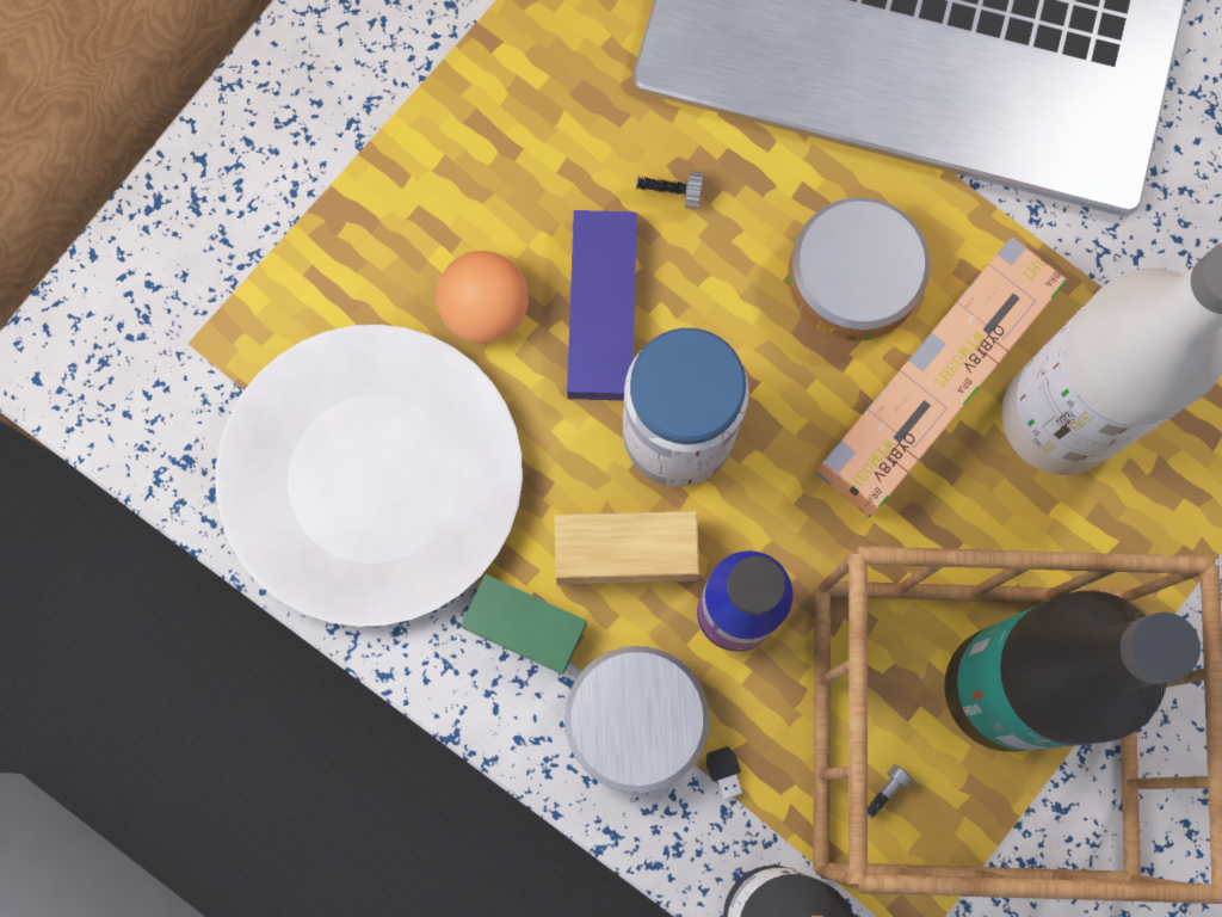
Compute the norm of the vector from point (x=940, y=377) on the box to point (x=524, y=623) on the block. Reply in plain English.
Estimated: 29.1 centimeters.
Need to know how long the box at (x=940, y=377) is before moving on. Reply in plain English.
19 centimeters, roughly.
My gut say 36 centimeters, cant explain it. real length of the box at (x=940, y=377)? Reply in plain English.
About 19 centimeters.
